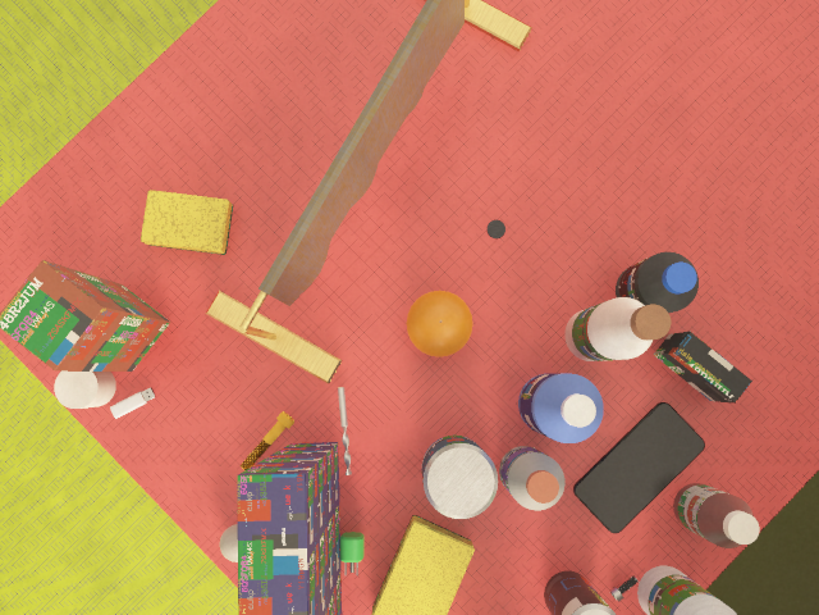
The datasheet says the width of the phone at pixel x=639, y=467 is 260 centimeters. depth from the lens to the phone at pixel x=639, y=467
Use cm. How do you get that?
260 centimeters can't be right, so I'll go by the picture.
Real size ≈ 7.1 cm
Opposite edges: (615, 443), (661, 490)
Size in pixels = √((661 - 615)² + (490 - 443)²) = 66 px
Focal length ≈ 800 px
Depth = focal length · real size / size in pixels = 800 · 7.1 / 66 = 86.1 cm
